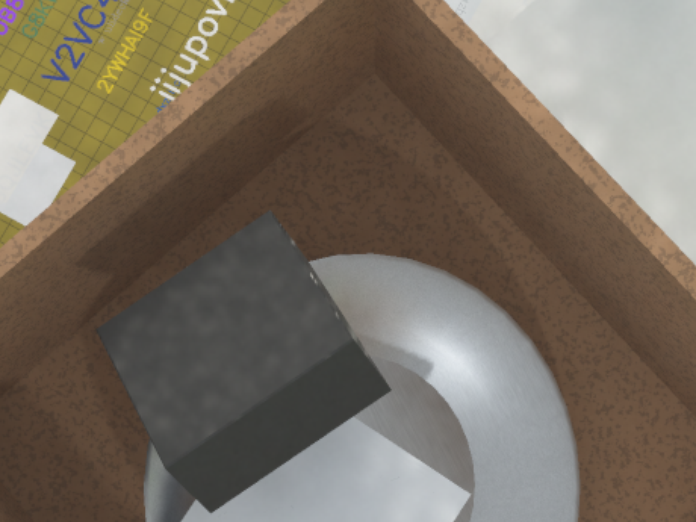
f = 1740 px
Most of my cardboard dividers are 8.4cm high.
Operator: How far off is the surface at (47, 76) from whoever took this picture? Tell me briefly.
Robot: Somewhere near 91cm.
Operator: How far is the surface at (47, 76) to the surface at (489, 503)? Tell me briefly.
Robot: About 31.9cm apart.
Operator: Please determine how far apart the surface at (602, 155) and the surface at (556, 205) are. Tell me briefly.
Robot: Just about 11.8cm.
